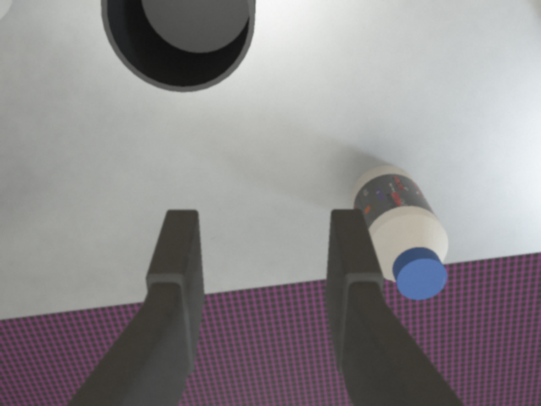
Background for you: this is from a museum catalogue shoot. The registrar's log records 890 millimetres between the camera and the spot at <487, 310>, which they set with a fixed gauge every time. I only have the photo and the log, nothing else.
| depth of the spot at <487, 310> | 890 millimetres. |
